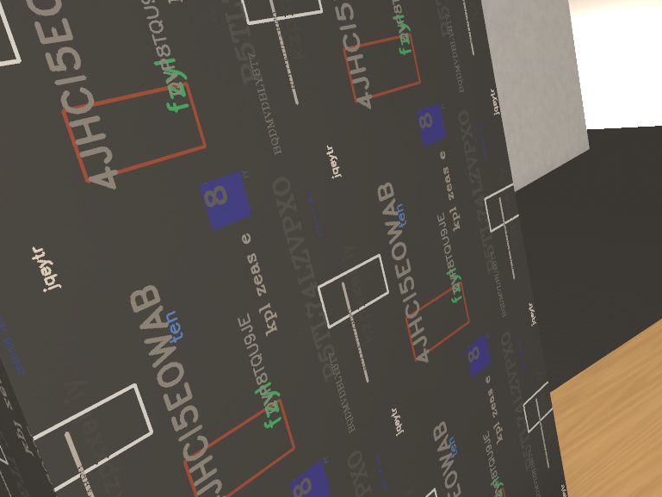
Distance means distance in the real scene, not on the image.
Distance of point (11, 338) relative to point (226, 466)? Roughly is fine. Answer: Just about 0.05 metres.
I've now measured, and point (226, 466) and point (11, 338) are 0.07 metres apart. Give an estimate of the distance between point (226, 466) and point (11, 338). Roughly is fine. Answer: It comes to 0.07 metres.
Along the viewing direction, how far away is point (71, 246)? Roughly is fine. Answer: The camera is 0.18 metres from point (71, 246).
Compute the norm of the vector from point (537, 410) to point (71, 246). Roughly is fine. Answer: It comes to 0.22 metres.
